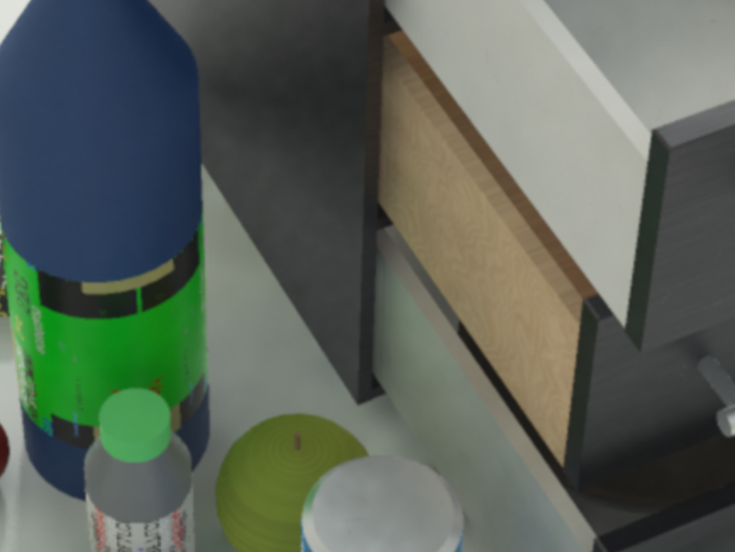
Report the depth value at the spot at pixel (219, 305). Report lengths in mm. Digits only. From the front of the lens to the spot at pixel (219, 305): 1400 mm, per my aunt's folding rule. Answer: 1400
